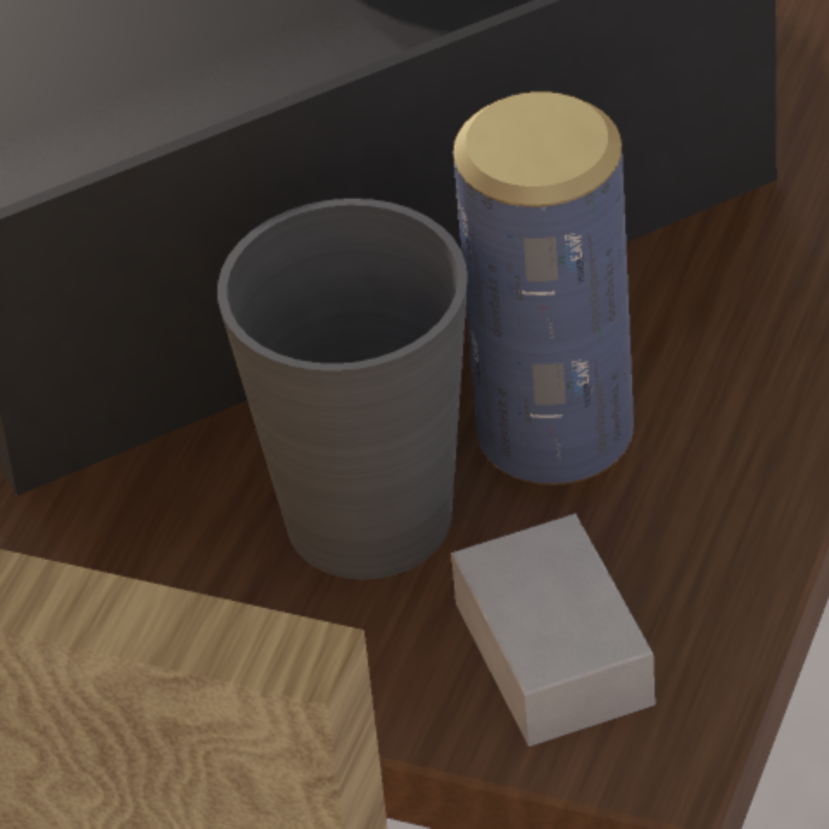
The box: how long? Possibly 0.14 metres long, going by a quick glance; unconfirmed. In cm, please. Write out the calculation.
Distance ~ 124.2 cm
Edge pixels: (507, 536), (601, 721)
Span in pixels = sqrt((601 - 507)**2 + (721 - 536)**2) = 208 px
Focal length ~ 3900 px
Actual span = distance * span in pixels / focal length = 124.2 * 208 / 3900 = 6.6 cm
